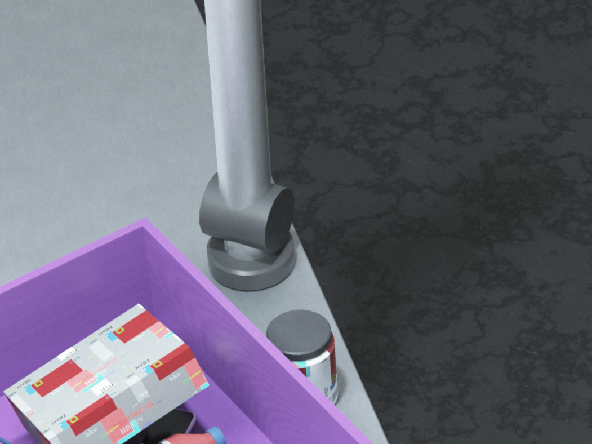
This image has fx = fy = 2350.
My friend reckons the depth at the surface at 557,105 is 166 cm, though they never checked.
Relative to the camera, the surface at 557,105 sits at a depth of 476 cm.
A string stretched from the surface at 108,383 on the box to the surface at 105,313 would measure 28 cm.
